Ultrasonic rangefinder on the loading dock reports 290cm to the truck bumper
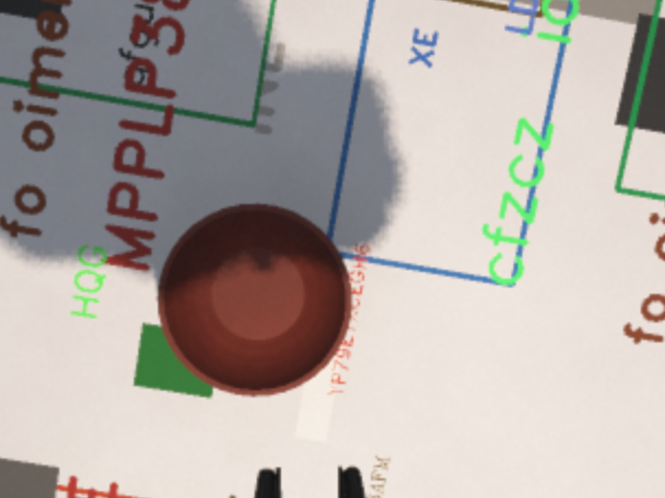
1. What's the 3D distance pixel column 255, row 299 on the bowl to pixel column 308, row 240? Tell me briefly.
4.2cm or so.
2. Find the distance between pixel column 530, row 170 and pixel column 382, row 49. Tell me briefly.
Somewhere around 9.3cm.
